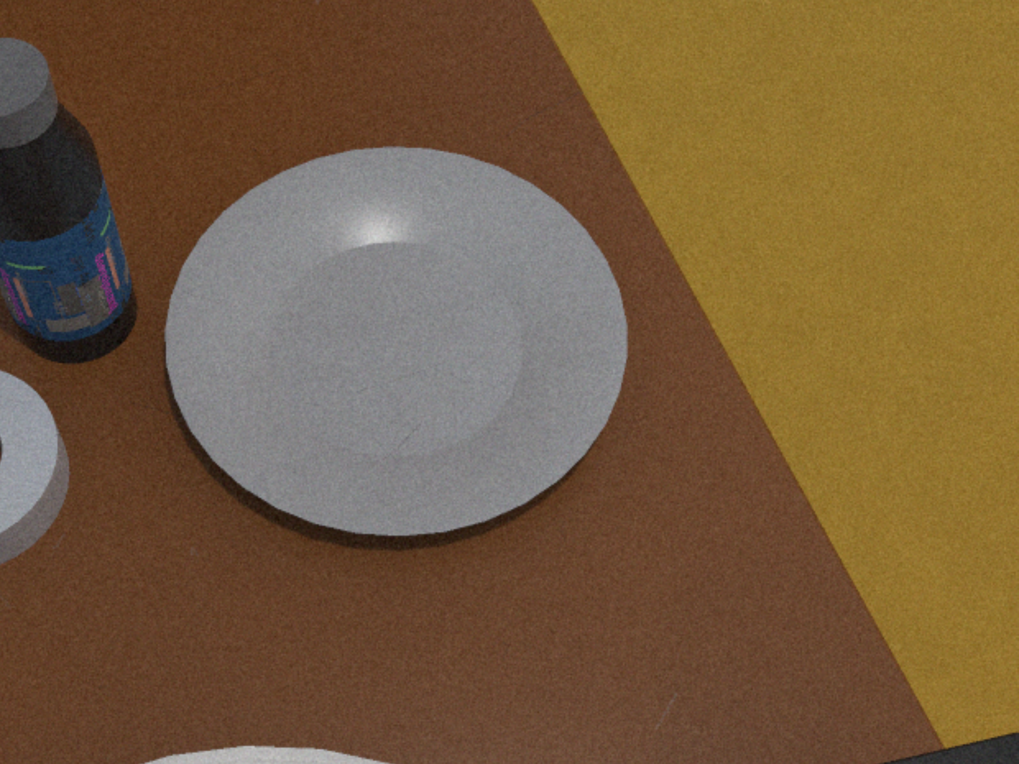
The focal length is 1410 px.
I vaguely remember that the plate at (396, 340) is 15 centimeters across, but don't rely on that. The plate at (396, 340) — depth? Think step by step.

Physical size: about 15.6 cm
Opposite edges: (166, 340), (625, 340)
Apparent size = 625 - 166 = 459 px
Depth = focal length * physical size / apparent size = 1410 * 15.6 / 459 = 47.9 cm
